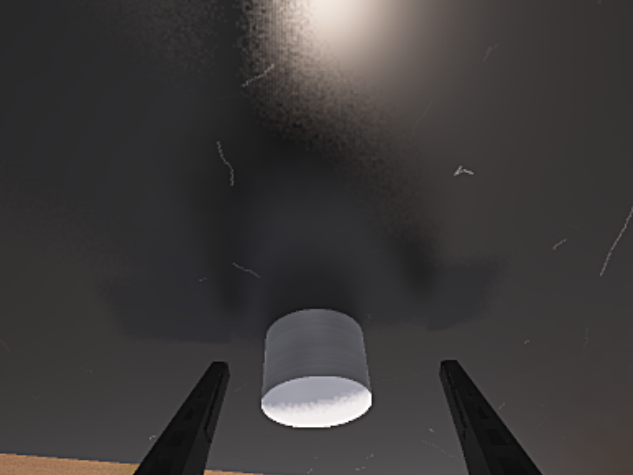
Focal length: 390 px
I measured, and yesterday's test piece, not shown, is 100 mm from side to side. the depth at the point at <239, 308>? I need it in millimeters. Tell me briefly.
It's 147 mm away.
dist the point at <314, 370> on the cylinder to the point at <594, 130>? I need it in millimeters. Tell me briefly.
108 mm or so.
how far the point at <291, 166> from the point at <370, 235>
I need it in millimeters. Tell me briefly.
Just about 36 mm.
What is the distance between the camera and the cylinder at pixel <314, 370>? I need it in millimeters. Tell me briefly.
It's roughly 130 mm from the lens.
